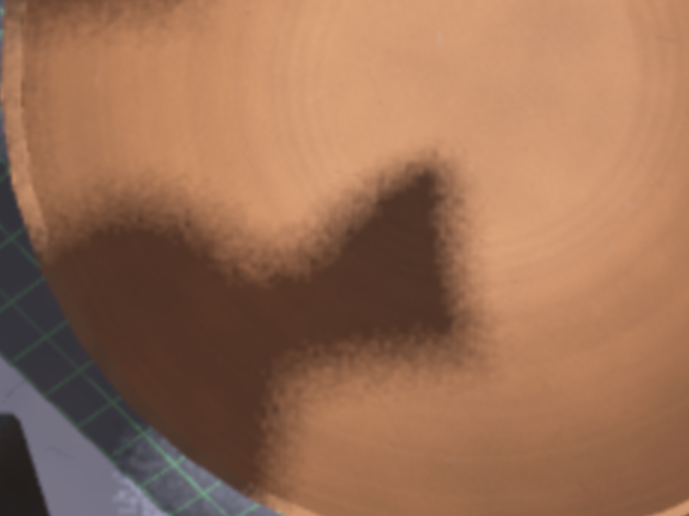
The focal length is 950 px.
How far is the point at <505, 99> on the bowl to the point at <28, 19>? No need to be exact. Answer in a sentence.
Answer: That's roughly 10 cm.
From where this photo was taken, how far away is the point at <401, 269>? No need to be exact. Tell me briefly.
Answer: Approximately 21 cm.
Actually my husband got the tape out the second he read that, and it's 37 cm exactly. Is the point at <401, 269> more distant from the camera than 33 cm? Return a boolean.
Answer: True
